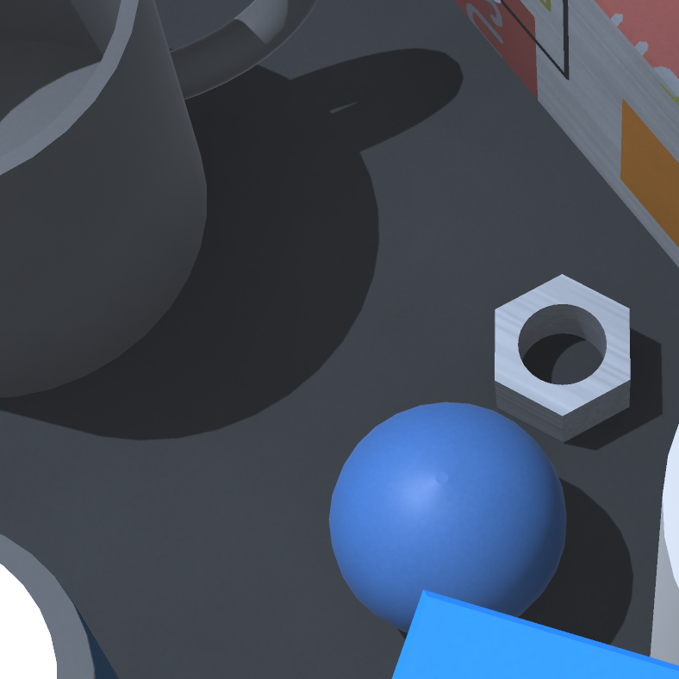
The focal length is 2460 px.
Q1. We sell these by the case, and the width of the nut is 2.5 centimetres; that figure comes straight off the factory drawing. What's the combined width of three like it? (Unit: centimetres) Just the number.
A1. 7.5

